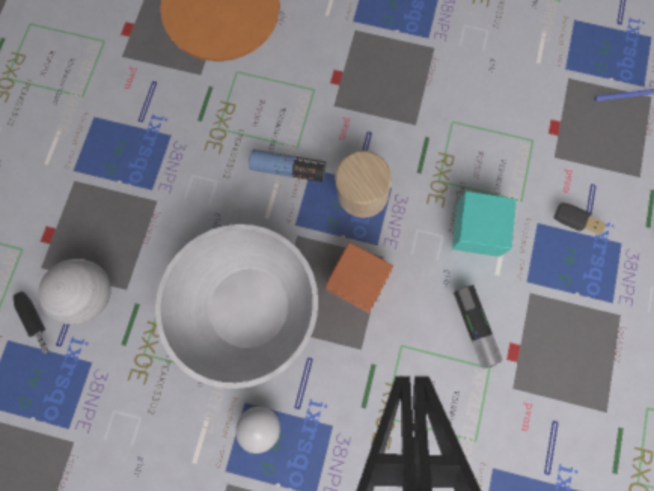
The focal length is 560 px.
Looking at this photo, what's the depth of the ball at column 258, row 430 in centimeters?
33.2 cm

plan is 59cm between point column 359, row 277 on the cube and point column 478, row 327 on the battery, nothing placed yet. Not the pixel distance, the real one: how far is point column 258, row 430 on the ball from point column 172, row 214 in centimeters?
15.2 cm

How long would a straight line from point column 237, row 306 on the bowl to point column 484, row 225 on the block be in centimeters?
16.4 cm

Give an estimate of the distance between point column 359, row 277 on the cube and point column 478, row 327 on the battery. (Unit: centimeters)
8.1 cm

